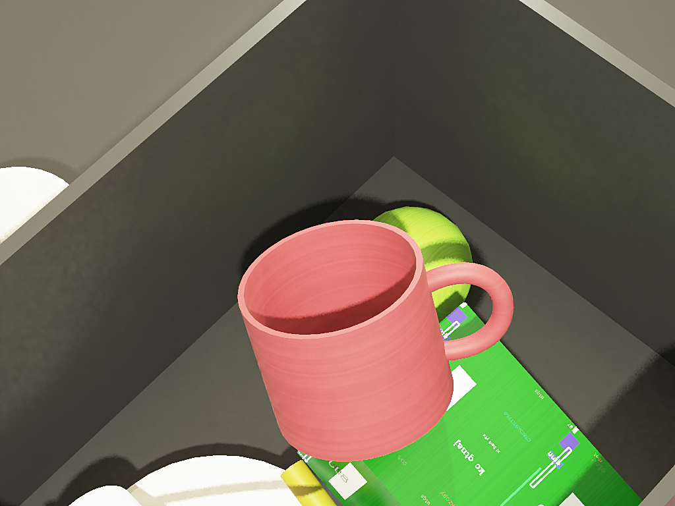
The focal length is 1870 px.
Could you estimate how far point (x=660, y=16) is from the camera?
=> About 46.7 in
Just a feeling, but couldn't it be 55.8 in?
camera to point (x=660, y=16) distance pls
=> About 46.7 in
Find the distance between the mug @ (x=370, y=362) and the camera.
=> About 33.4 in
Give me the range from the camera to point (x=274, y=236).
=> About 41.9 in
